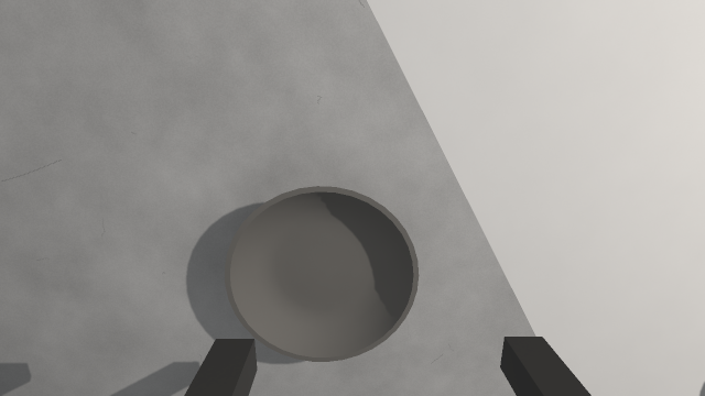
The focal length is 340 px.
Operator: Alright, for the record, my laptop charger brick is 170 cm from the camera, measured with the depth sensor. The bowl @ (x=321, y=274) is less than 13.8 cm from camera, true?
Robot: Nope.
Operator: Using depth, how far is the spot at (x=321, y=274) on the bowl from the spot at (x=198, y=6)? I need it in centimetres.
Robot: 15.5 cm.
